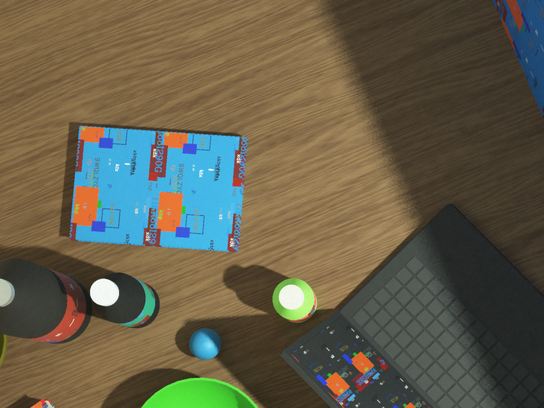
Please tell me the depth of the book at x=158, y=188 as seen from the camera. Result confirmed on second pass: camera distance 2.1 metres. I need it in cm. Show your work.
Depth ≈ 210.0 cm, as given
No estimate is needed, so the answer is 210.0 cm.
